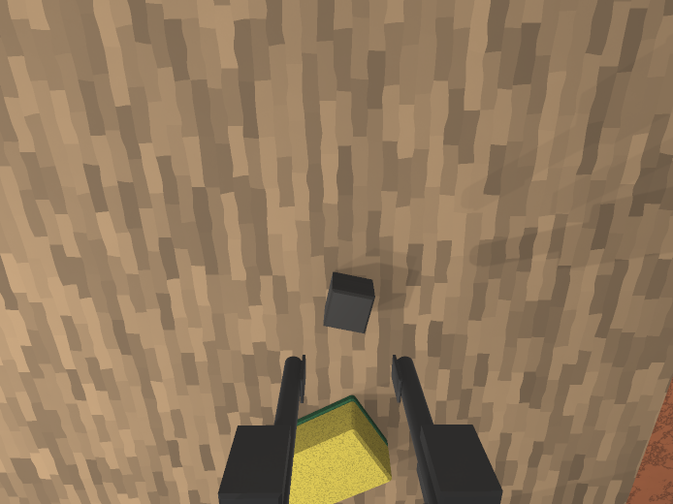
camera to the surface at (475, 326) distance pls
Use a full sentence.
The surface at (475, 326) is at a depth of 276 millimeters.
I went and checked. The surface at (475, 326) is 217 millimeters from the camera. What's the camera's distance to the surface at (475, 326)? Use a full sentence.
The surface at (475, 326) sits 217 millimeters from the camera.
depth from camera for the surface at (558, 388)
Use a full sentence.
The scene depth at the surface at (558, 388) is 232 millimeters.
